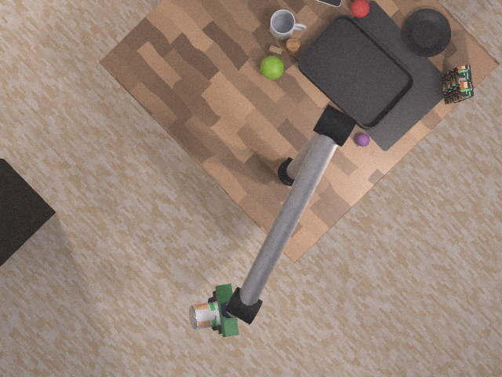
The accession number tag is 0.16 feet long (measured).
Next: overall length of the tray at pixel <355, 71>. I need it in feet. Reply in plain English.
Estimated 1.1 feet.
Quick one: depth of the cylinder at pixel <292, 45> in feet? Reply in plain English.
Depth: 7.1 feet.
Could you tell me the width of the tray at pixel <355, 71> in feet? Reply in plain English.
Maybe 0.7 feet.
